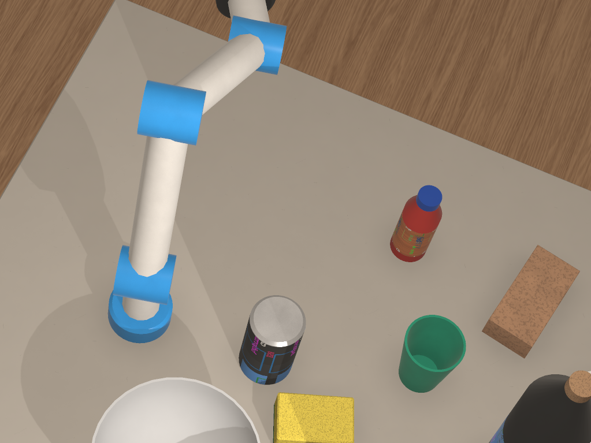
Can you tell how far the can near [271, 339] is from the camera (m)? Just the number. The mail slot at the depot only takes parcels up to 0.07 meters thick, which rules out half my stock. 1.83
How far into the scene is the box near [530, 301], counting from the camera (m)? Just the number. 1.99
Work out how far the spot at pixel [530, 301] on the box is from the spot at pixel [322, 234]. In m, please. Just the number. 0.28
